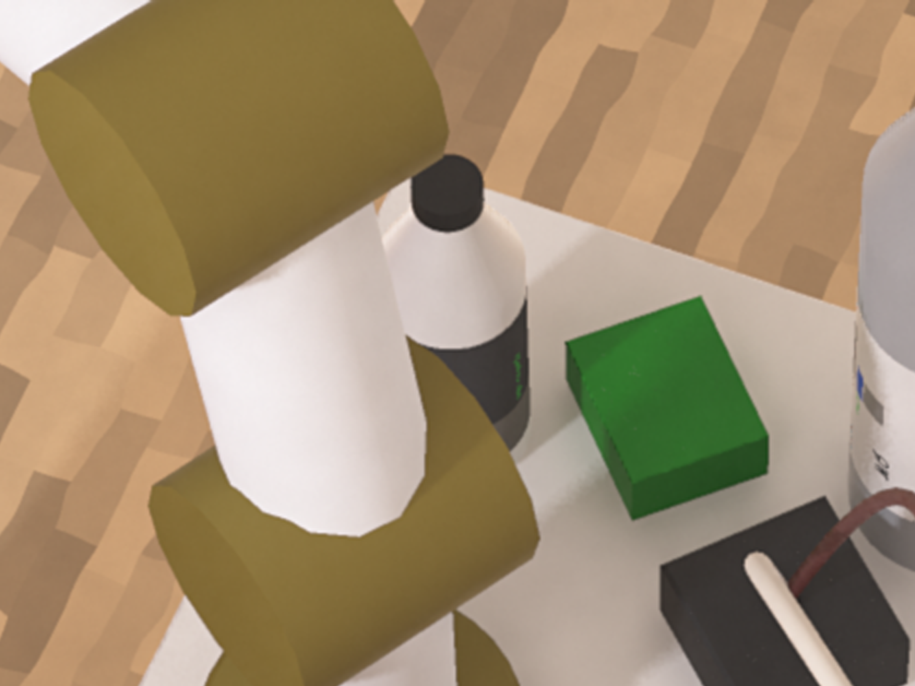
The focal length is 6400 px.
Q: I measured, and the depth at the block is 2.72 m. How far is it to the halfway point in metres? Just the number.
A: 1.36
